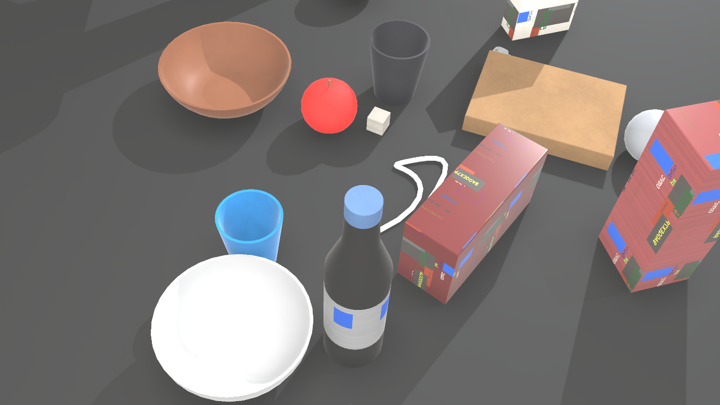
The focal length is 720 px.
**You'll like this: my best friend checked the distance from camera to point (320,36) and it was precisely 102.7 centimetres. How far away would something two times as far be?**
205.4 centimetres

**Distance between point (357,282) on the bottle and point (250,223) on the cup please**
22.1 centimetres

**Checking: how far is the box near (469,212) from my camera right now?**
72.7 centimetres

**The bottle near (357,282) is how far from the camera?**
60.2 centimetres

